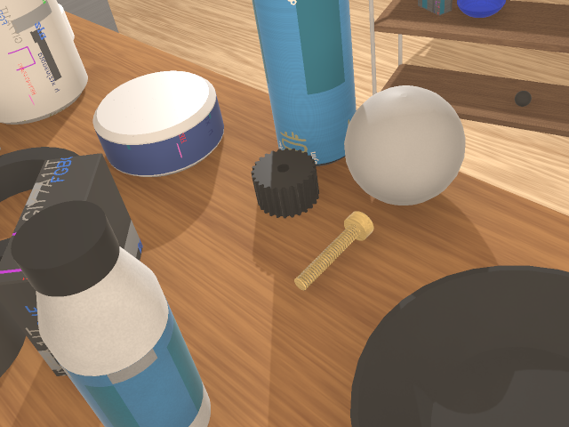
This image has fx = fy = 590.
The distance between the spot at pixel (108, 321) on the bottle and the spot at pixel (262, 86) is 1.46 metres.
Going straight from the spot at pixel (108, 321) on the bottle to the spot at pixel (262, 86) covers 1.46 metres.
